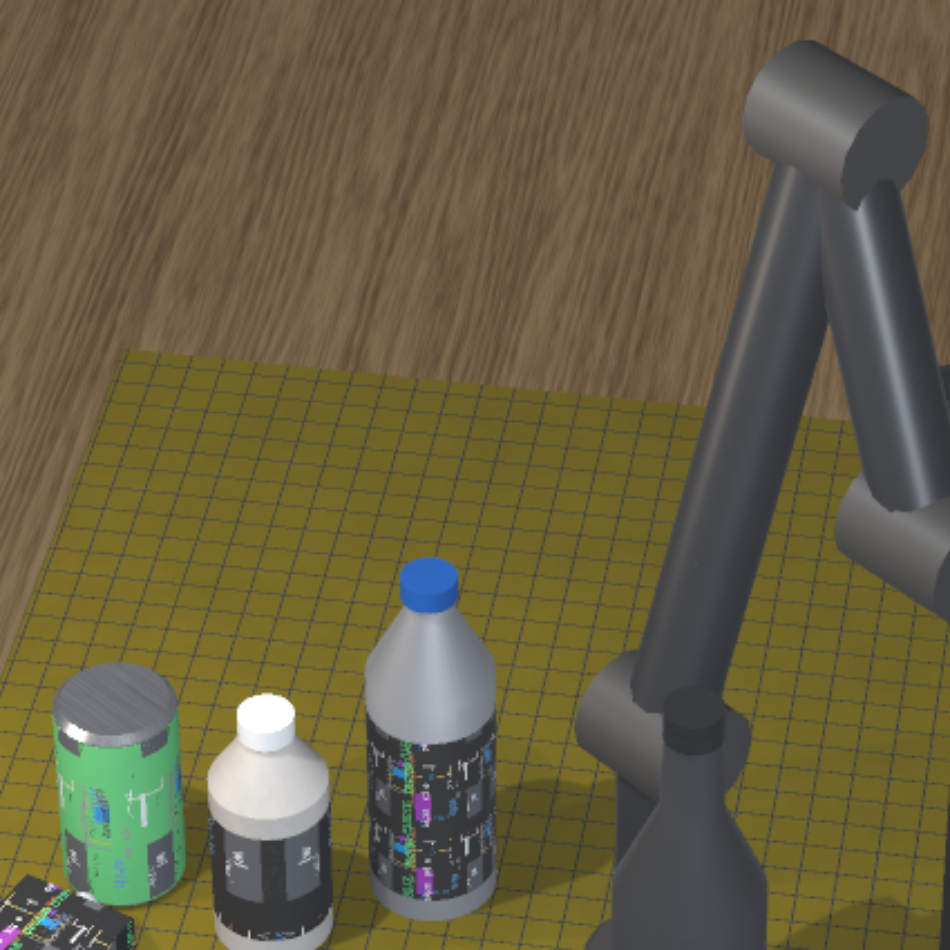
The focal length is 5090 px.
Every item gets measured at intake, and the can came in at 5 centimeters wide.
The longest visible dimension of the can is 10 centimeters.
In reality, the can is 5 centimeters wide.
